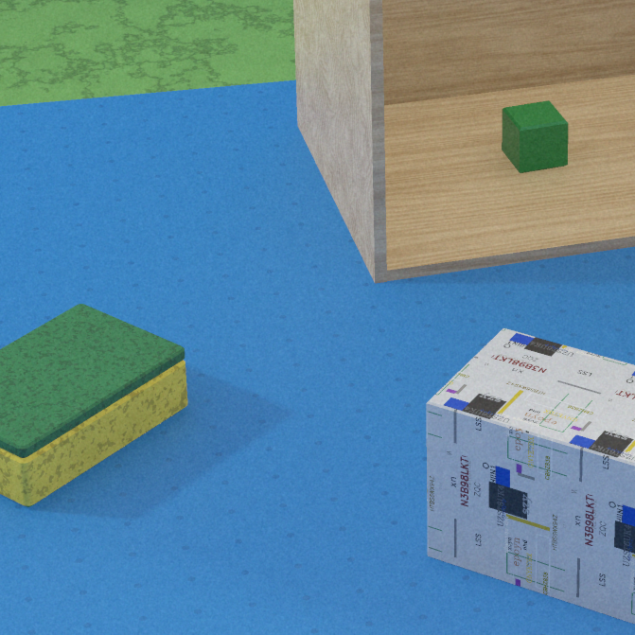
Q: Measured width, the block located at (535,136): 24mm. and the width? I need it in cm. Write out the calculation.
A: Real span = 2.4 cm (given)
There's nothing to calculate: the width is 2.4 cm.
